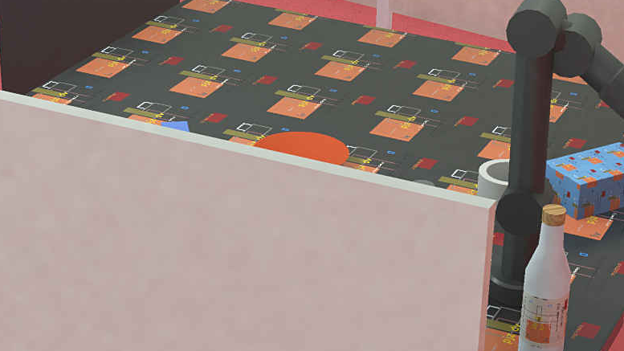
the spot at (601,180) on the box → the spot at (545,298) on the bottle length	0.5m.
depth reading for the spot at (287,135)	2.8m.
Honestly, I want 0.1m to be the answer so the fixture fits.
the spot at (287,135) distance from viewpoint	2.8m.
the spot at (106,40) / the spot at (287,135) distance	1.4m.
